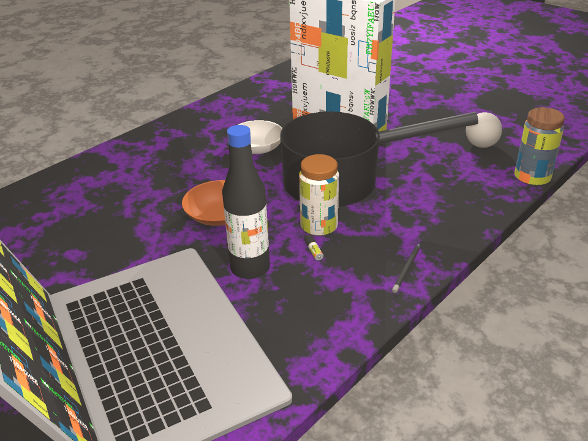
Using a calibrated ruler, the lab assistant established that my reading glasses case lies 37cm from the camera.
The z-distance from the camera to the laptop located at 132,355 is 82cm.
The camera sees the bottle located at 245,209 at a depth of 87.7cm.
